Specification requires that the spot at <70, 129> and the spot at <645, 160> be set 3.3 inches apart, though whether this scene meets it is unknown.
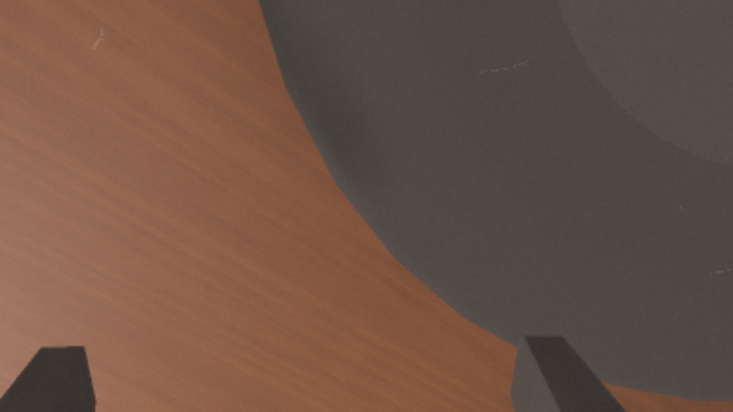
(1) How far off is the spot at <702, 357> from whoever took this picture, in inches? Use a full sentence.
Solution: Relative to the camera, the spot at <702, 357> sits at a depth of 6.5 inches.
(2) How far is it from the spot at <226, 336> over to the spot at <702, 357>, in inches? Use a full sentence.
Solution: A straight line from the spot at <226, 336> to the spot at <702, 357> would be 4.6 inches long.
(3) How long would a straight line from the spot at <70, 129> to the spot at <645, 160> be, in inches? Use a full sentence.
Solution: The 3D distance between the spot at <70, 129> and the spot at <645, 160> comes to 5 inches.
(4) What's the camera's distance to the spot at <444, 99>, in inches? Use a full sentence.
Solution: Measured from the camera, the spot at <444, 99> is 5.1 inches away.
